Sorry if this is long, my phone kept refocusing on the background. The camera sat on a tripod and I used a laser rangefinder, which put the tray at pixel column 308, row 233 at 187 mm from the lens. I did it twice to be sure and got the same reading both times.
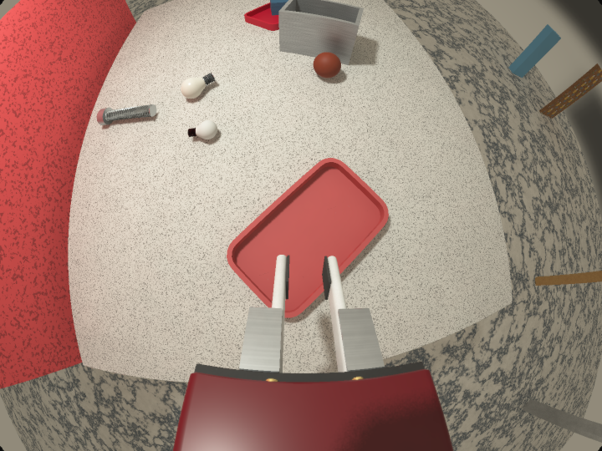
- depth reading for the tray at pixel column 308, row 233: 187 mm
